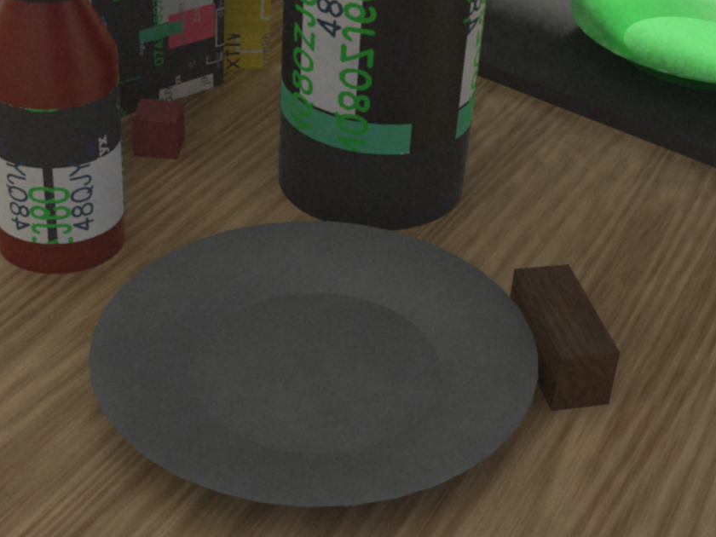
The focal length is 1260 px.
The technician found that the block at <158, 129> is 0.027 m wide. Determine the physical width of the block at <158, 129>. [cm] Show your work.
True span = 2.7 cm (from the question)
No estimate is needed, so the answer is 2.7 cm.
